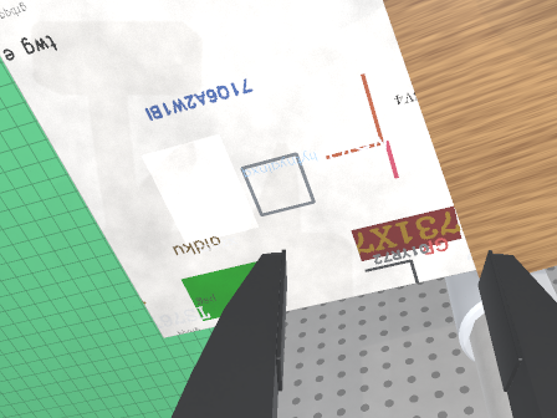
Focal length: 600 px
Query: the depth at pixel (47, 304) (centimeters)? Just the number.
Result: 138.4
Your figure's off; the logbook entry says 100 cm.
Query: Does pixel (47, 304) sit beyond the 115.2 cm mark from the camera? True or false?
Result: False
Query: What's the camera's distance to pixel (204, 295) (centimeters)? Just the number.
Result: 38.4
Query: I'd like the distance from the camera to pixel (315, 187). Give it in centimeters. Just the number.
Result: 33.5
